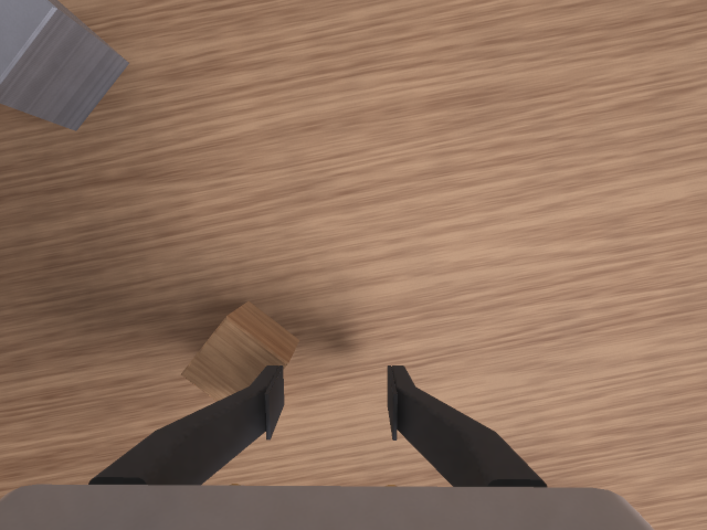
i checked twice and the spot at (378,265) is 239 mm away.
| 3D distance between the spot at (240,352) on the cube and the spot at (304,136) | 144 mm |
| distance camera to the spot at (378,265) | 239 mm |
